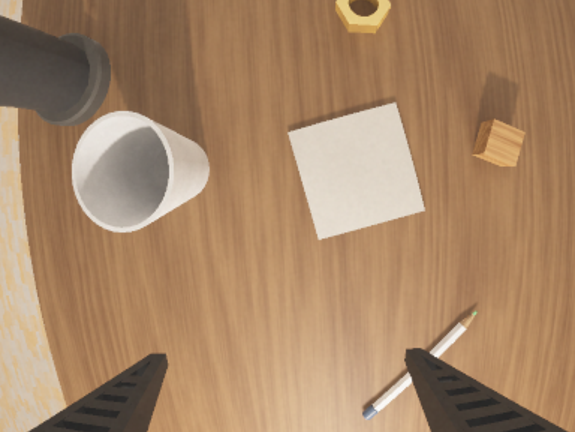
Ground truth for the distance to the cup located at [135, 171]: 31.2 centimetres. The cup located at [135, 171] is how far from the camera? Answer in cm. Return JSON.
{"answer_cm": 31.2}
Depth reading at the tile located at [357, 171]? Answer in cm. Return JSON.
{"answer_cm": 32.1}
